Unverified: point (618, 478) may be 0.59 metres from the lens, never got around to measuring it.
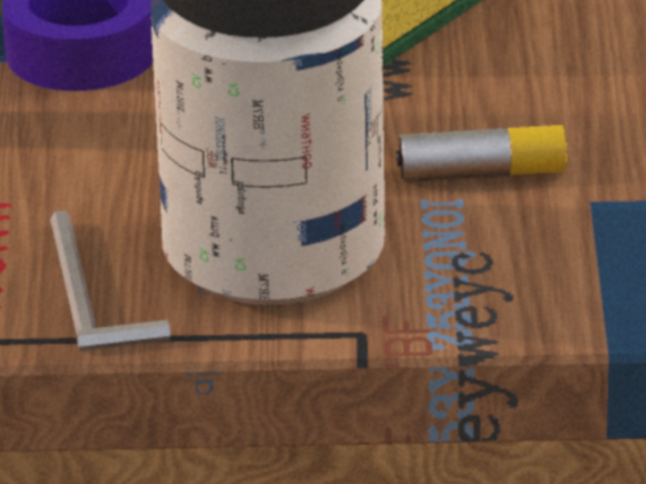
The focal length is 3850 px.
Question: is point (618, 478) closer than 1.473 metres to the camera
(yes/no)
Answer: No.

